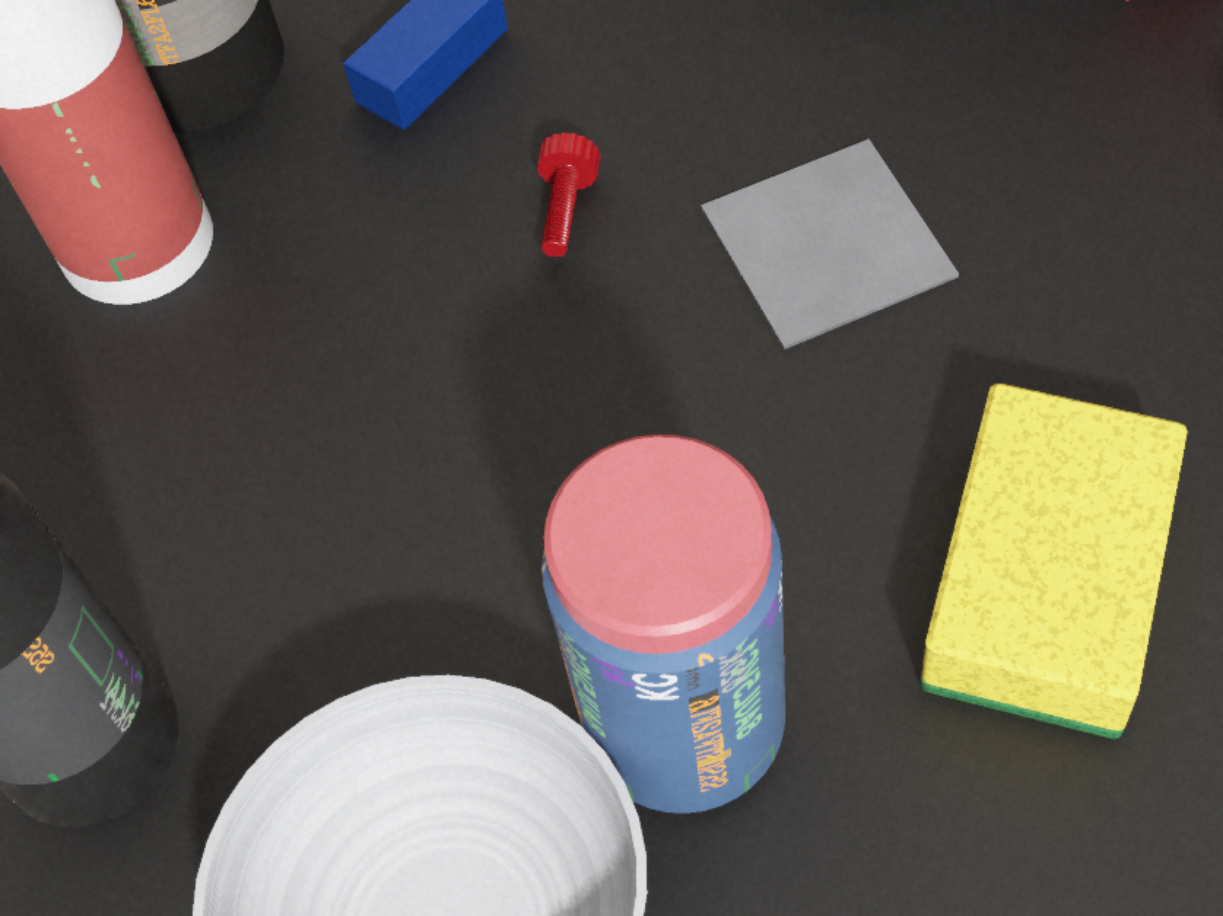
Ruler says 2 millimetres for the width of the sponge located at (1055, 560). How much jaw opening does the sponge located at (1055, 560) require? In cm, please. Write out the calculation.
2 millimetres can't be right, so I'll go by the picture.
Depth ≈ 60.9 cm
Edge pixels: (952, 537), (1158, 583)
Span in pixels = √((1158 - 952)² + (583 - 537)²) = 211 px
Focal length ≈ 1860 px
True span = depth · span in pixels / focal length = 60.9 · 211 / 1860 = 6.9 cm
